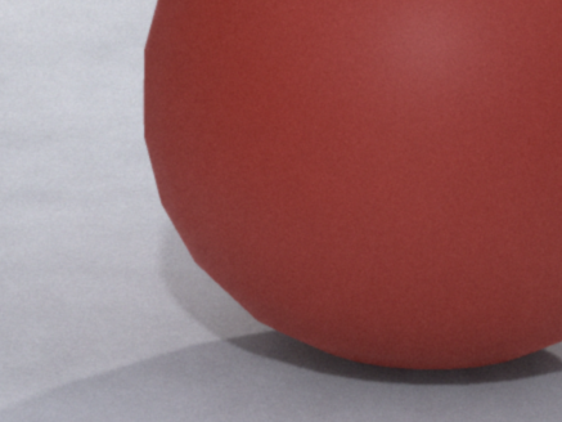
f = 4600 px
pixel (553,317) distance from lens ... 24.1 inches.
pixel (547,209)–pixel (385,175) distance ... 0.9 inches.
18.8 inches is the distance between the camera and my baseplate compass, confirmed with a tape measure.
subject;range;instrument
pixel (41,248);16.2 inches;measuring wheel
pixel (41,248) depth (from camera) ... 16.2 inches.
